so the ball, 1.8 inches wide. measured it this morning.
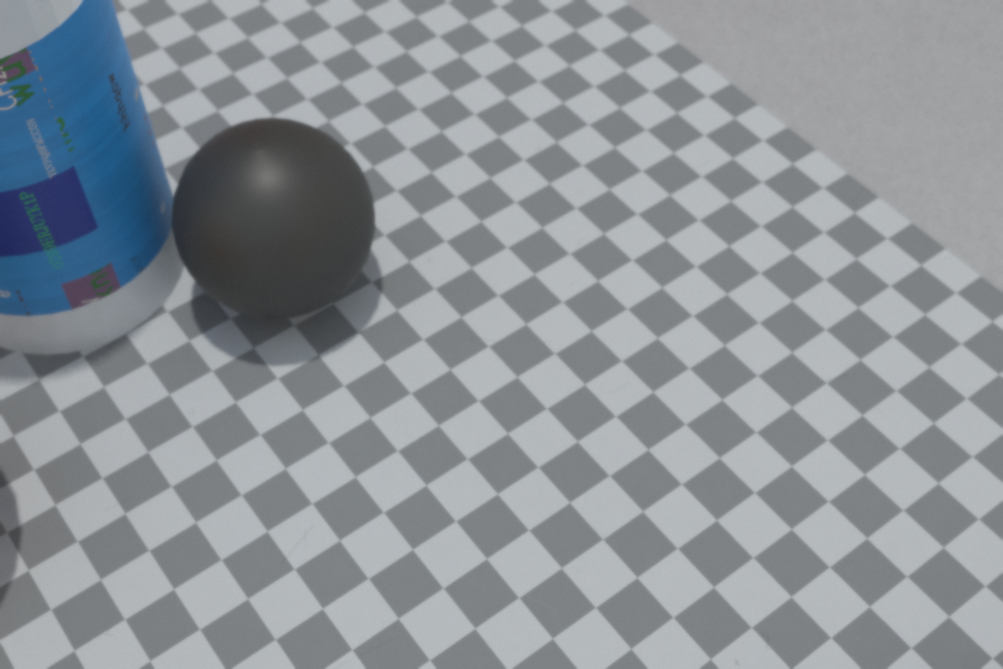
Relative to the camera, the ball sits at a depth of 10.7 inches.
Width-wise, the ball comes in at 1.8 inches.
